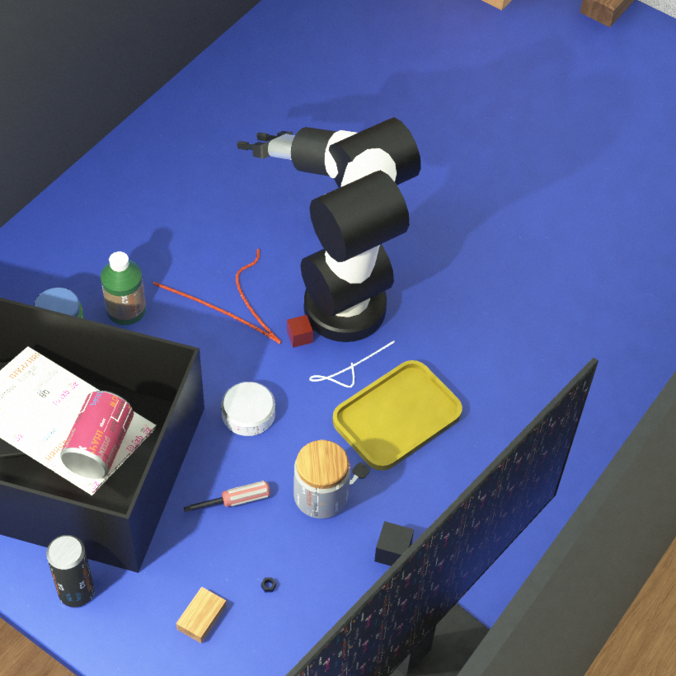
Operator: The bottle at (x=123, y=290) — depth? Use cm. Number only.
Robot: 231
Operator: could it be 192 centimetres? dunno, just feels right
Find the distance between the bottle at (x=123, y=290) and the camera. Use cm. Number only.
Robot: 231
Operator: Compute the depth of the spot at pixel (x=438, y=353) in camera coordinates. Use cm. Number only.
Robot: 238
